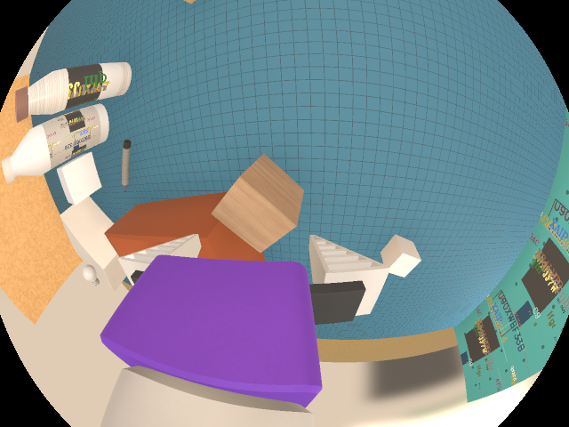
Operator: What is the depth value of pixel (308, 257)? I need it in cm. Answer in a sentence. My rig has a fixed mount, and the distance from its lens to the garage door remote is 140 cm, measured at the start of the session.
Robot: That's 21.6 cm.
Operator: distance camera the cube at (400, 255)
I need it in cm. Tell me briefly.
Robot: 15.6 cm or so.
